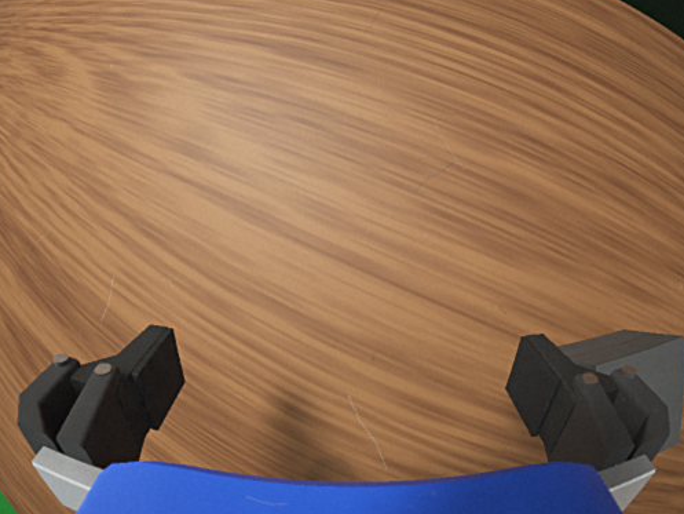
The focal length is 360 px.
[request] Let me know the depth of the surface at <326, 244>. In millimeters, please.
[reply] 157
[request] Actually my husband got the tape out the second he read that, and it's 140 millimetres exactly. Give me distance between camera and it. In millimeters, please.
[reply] 140
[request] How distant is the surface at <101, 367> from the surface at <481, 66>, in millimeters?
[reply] 176
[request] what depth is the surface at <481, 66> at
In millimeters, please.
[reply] 138
